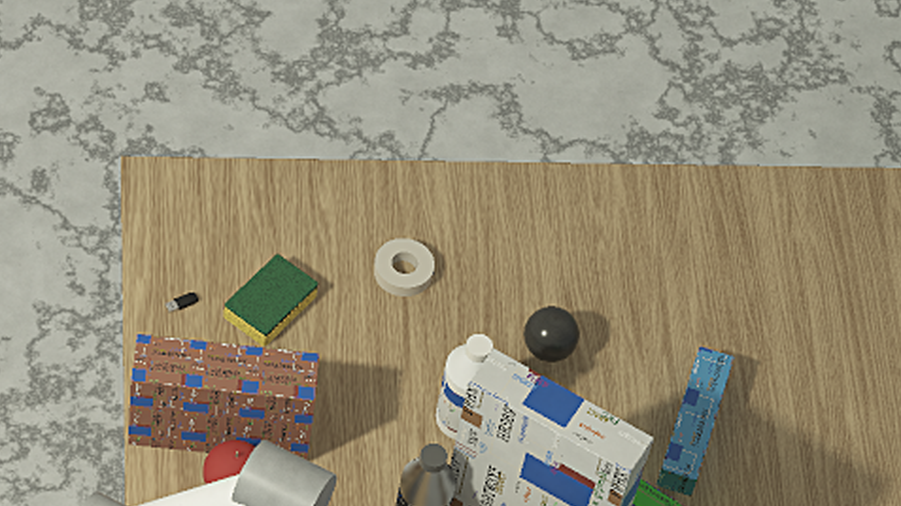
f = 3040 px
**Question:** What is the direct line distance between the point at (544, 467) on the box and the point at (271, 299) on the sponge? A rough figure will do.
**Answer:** 0.5 meters

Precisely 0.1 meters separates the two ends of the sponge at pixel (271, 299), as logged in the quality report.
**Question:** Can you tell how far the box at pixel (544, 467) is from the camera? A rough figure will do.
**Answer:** 3.2 meters

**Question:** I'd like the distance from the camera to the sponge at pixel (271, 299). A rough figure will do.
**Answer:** 3.5 meters

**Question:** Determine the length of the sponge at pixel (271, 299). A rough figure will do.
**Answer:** 0.1 meters

